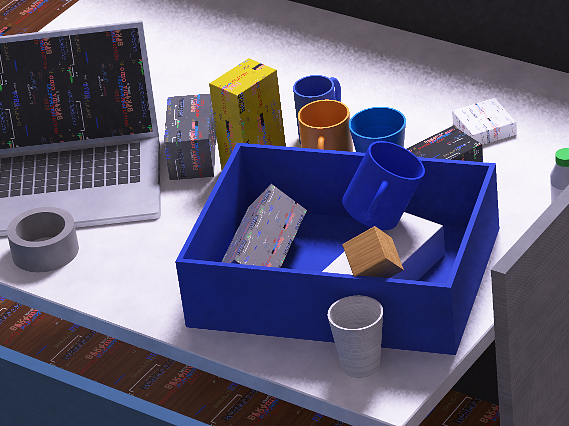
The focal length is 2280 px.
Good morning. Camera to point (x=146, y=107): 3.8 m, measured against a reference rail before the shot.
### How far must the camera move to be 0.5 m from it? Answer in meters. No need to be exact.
3.3 m

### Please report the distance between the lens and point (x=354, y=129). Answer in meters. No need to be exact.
3.7 m

